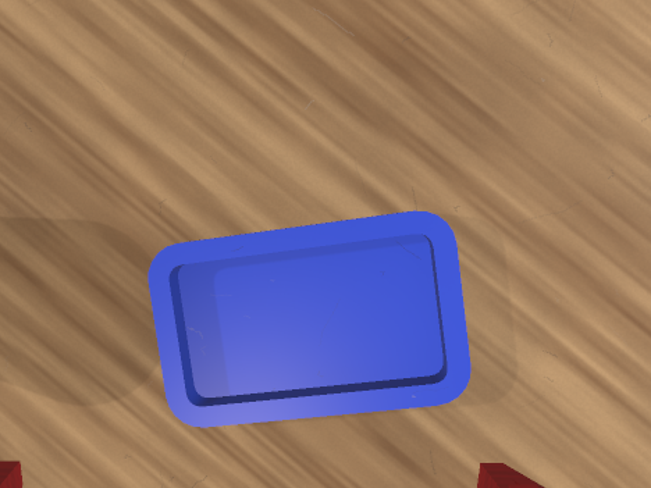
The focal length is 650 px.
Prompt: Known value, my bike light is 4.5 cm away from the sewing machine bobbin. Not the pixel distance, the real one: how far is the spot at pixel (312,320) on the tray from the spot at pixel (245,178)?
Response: About 5.6 cm.

